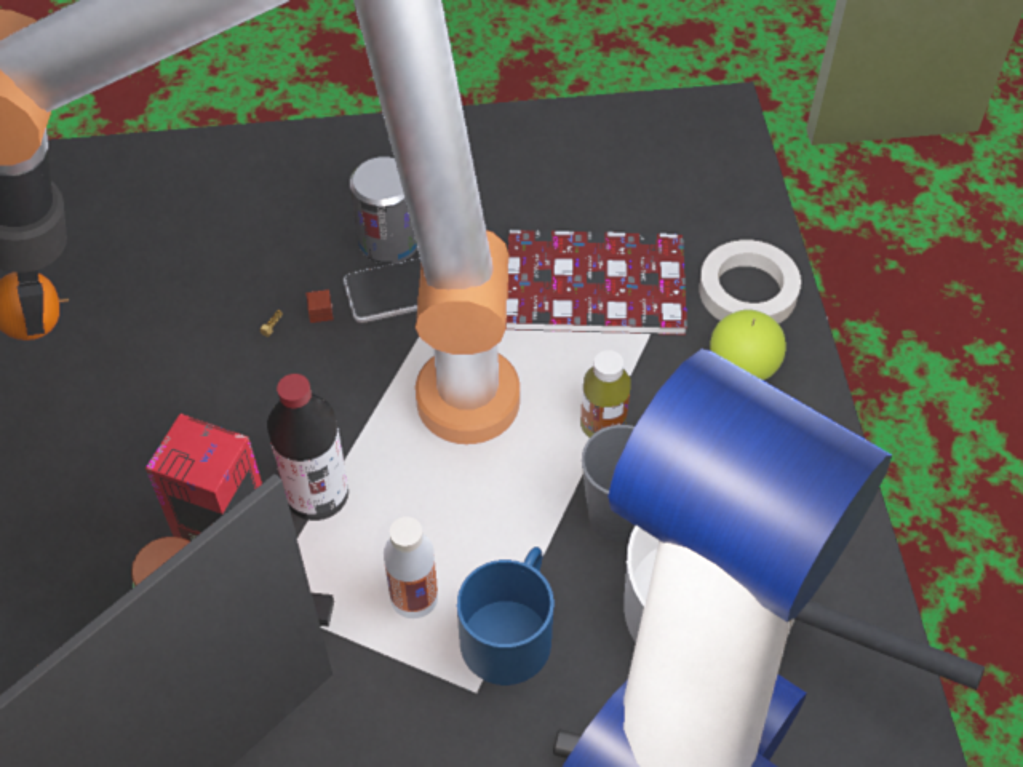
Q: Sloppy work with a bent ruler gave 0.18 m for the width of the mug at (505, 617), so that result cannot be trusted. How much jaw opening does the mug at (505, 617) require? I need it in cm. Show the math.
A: Distance ≈ 134.6 cm
Edge pixels: (457, 615), (552, 615)
Size in the image = 552 - 457 = 95 px
Focal length ≈ 1390 px
True size = distance * size in the image / focal length = 134.6 * 95 / 1390 = 9.2 cm
